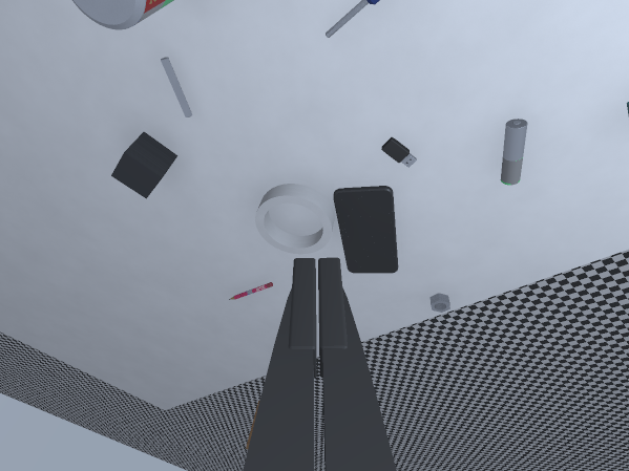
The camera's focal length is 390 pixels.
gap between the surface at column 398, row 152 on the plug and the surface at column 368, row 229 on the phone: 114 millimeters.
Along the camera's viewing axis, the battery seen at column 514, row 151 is 378 millimeters out.
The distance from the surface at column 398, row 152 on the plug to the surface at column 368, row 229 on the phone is 114 millimeters.
